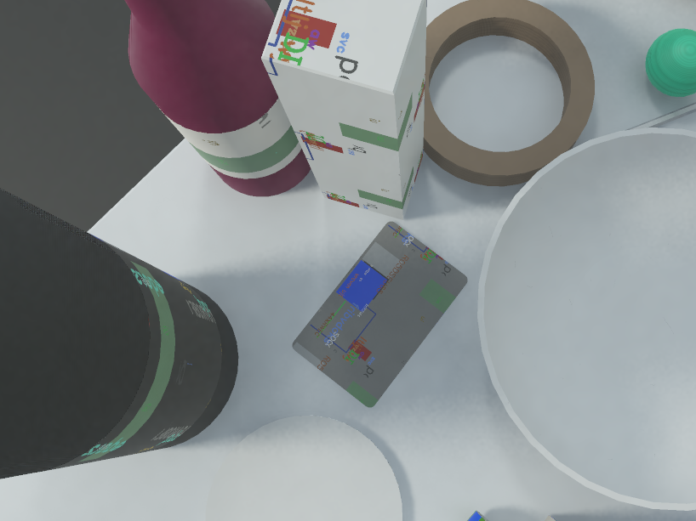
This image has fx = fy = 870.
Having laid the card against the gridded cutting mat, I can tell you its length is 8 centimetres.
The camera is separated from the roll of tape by 45 centimetres.
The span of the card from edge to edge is 5 centimetres.
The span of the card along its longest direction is 8 centimetres.
